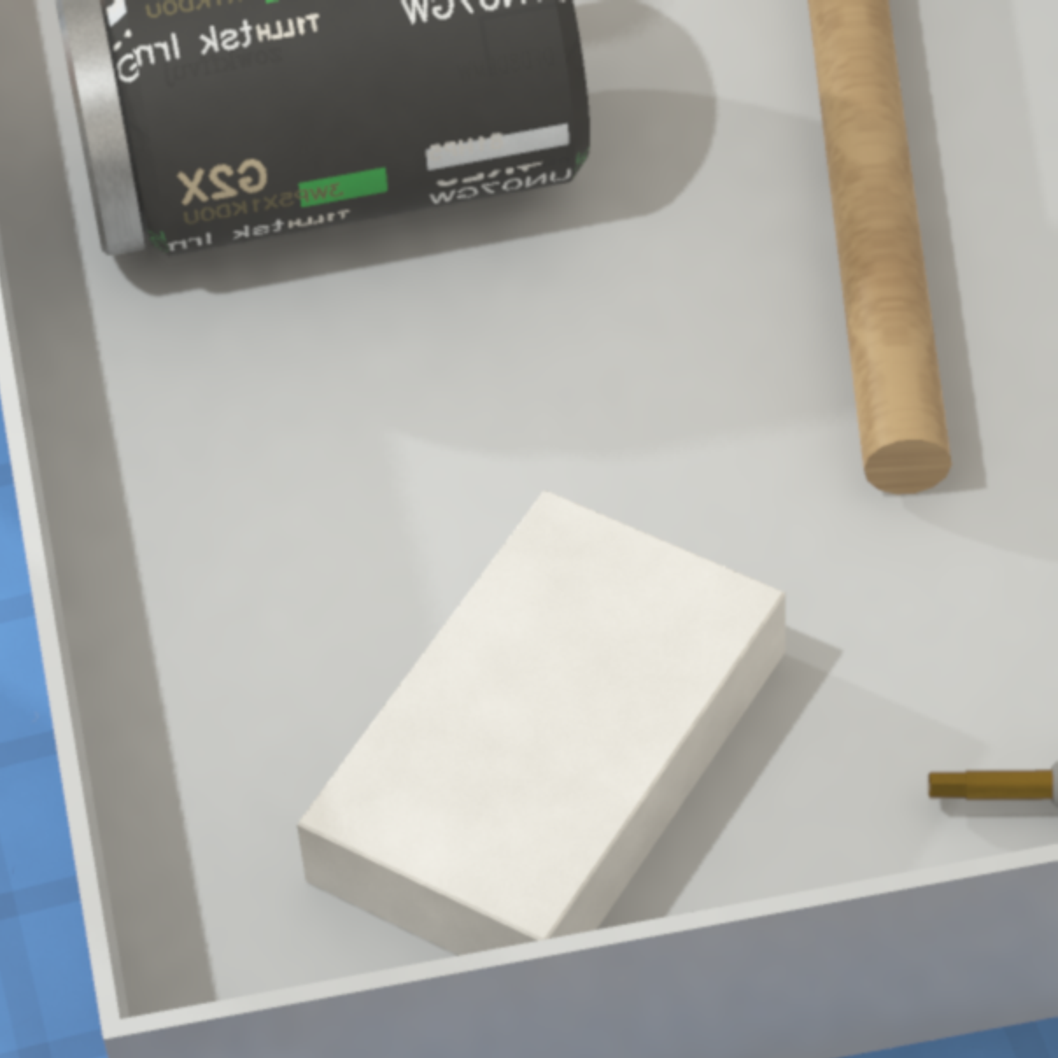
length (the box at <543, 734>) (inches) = 5.3
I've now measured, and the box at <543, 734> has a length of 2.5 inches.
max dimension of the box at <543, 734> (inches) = 2.5
